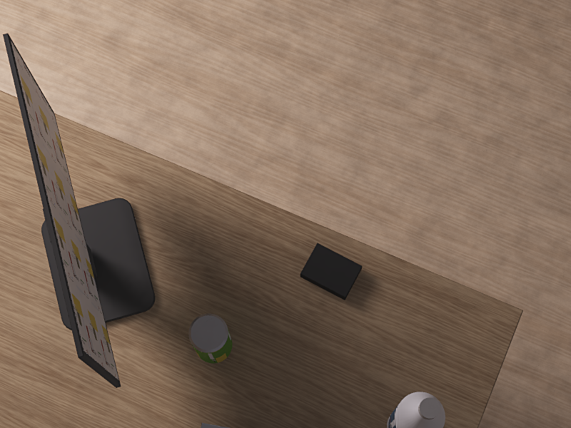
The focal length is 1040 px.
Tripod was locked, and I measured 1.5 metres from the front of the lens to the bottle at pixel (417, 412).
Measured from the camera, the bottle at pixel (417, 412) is 1.5 metres away.
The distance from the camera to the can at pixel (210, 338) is 1.68 metres.
